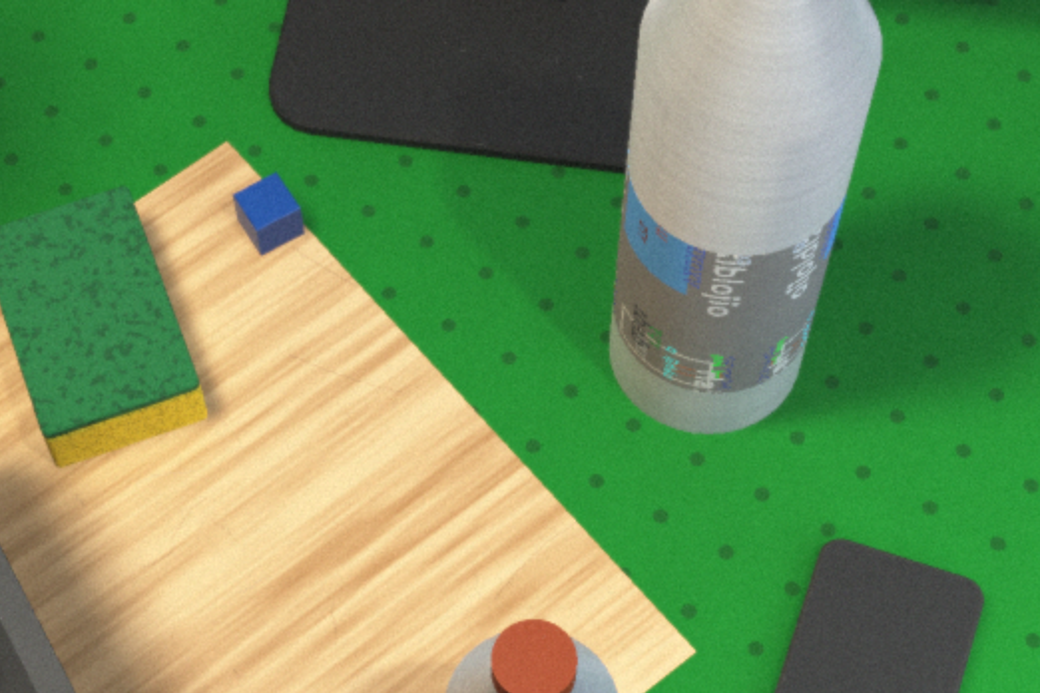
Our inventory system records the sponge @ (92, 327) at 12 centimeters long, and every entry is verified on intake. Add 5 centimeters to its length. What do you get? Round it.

17 centimeters

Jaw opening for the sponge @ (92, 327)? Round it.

7 centimeters

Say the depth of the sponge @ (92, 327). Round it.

99 centimeters

